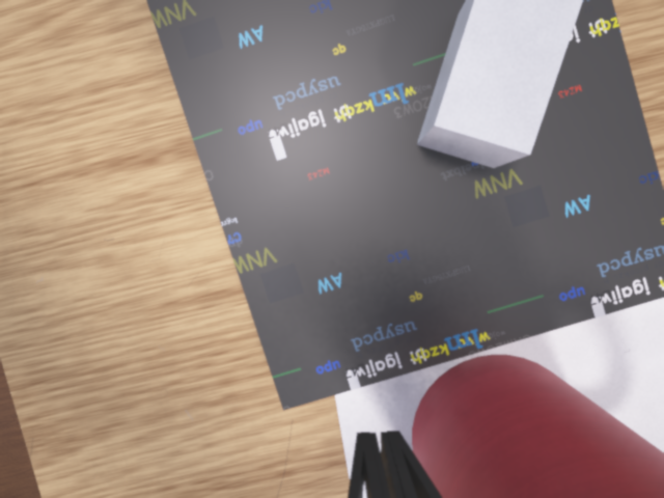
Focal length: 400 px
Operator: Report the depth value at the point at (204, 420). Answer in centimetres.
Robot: 17.8
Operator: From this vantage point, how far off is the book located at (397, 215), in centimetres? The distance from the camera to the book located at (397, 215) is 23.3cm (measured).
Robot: 23.3
